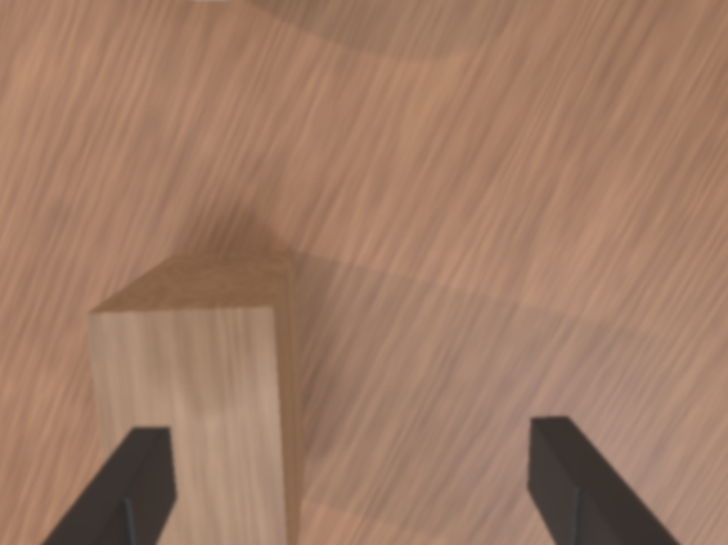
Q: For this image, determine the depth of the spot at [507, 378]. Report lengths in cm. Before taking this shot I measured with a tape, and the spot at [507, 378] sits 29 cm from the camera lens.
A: 29 cm.
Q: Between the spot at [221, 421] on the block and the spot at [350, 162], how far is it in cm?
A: 13.3 cm.
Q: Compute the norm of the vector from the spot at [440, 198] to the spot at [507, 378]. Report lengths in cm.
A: 10 cm.
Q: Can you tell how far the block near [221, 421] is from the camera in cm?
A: 18.5 cm.
